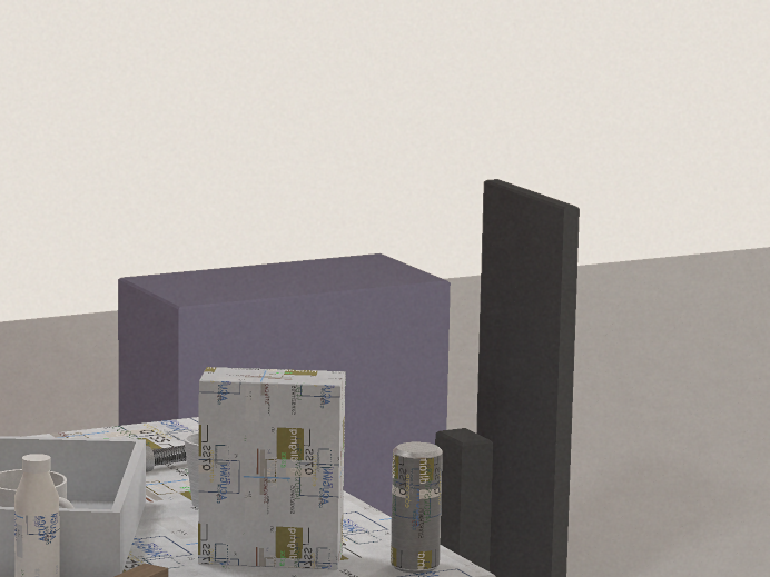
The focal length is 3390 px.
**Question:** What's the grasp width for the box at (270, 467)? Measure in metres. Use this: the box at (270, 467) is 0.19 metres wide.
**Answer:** 0.19

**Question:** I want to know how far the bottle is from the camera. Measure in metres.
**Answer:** 4.35

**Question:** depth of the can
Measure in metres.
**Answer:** 4.42

